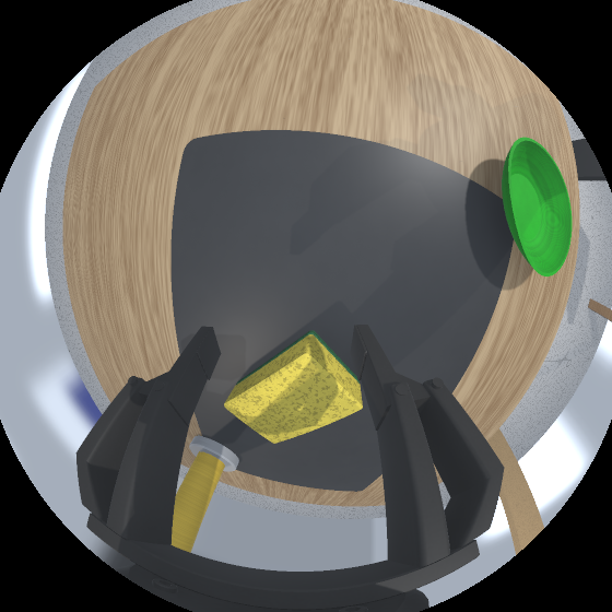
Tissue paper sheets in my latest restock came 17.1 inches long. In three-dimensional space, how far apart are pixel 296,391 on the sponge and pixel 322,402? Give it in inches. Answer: ~0.9 inches
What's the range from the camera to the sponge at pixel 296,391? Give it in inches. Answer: Close to 5.4 inches.
